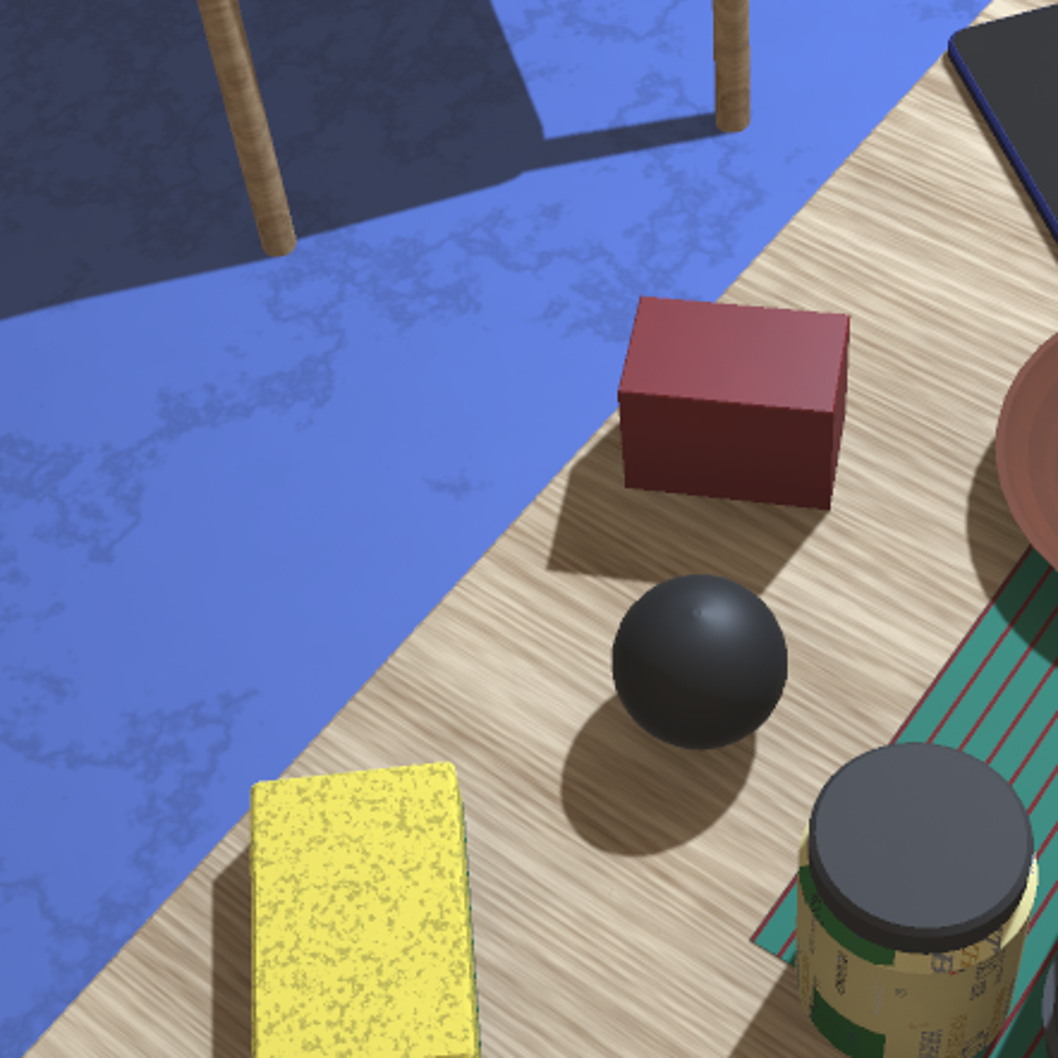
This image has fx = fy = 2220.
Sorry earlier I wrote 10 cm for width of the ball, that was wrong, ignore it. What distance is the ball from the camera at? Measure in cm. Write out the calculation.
Real size ≈ 5.8 cm
Edges: (611, 661), (786, 661)
Size in the image = 786 - 611 = 175 px
Distance = focal length × real size / size in the image = 2220 × 5.8 / 175 = 73.6 cm
